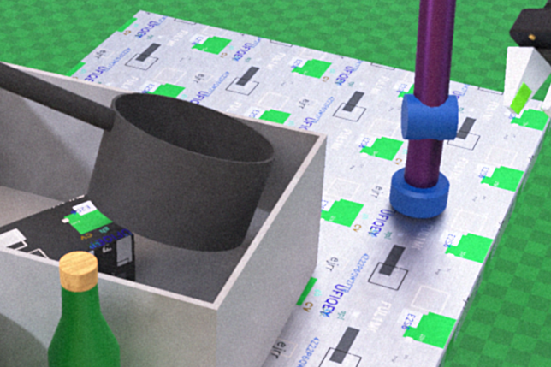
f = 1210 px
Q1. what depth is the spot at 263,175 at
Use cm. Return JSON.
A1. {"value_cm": 116.6}

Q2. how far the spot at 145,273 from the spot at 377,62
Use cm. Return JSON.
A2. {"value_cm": 199.4}

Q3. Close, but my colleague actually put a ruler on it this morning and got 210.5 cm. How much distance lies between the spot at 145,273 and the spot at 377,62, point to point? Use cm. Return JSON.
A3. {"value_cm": 210.5}

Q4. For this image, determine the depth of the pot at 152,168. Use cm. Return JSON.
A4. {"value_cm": 118.2}

